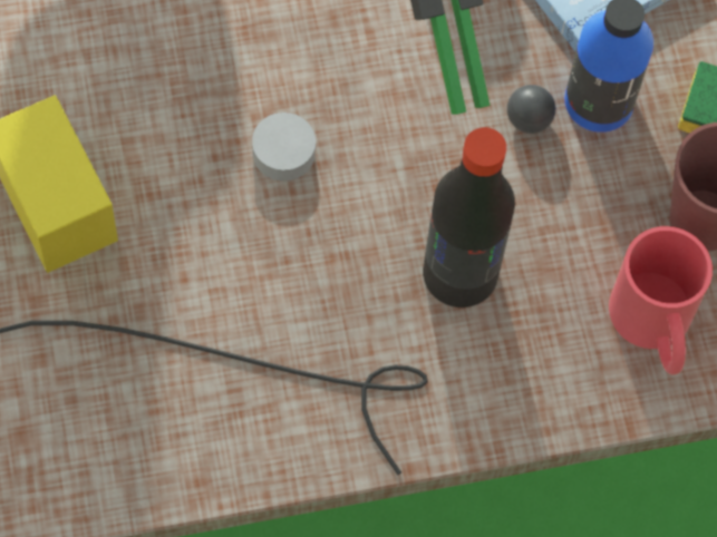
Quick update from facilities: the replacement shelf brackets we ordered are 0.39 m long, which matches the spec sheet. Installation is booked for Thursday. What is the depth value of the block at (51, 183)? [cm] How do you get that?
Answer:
Physical span ≈ 6.6 cm
Edges: (13, 202), (91, 163)
Span in pixels = √((91 - 13)² + (202 - 163)²) = 87 px
Focal length ≈ 2200 px
Depth = focal length · physical span / span in pixels = 2200 · 6.6 / 87 = 166.9 cm
